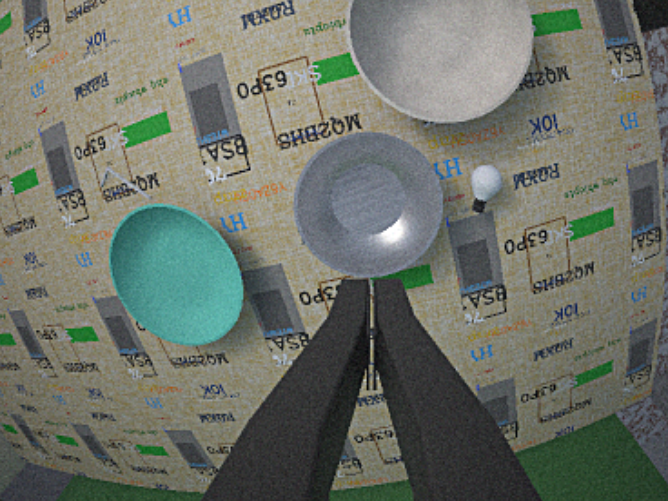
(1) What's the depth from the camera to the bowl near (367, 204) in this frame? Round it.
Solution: It's 13 inches away.
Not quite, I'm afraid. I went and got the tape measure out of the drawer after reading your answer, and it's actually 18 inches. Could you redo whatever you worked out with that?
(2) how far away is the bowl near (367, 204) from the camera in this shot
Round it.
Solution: Based on your figure, 18 inches.
